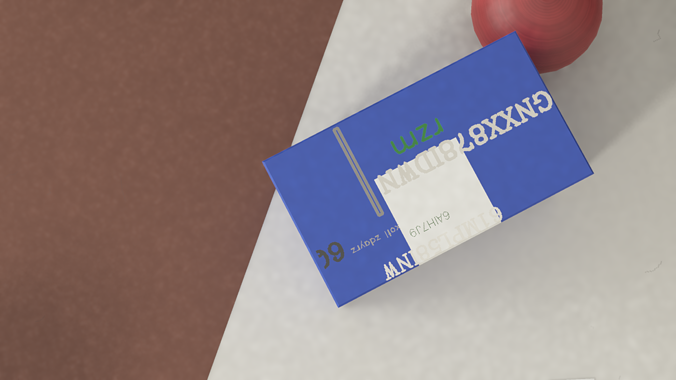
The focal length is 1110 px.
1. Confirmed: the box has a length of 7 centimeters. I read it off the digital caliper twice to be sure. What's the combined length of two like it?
14 centimeters
